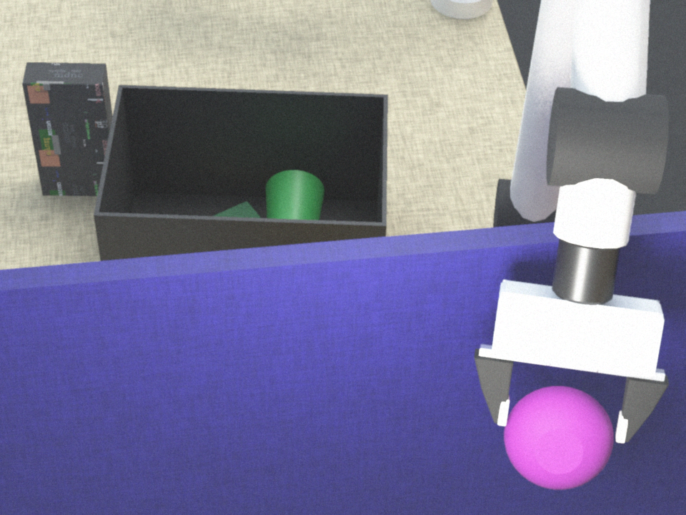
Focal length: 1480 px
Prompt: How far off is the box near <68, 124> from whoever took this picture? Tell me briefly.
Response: The depth is 66.1 inches.

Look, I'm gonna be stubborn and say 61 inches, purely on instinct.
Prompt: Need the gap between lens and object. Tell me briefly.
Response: About 66.1 inches.

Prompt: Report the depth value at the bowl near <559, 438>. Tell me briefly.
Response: I'd estimate 42.5 inches.

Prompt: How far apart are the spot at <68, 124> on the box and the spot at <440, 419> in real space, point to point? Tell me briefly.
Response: Estimated: 25.4 inches.

